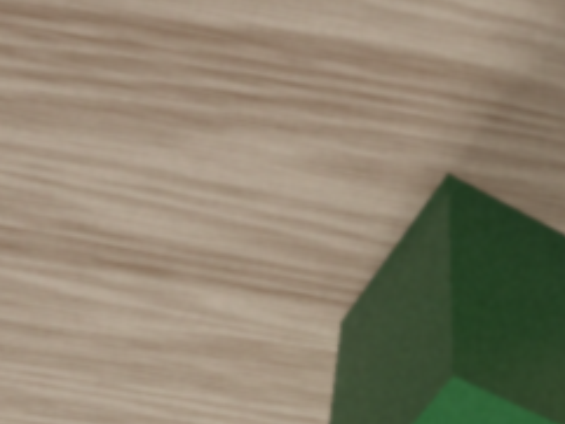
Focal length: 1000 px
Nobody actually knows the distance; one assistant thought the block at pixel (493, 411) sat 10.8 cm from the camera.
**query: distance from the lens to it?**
12 cm

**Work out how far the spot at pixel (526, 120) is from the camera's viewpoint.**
15 cm

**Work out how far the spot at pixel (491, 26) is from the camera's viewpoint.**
14.3 cm

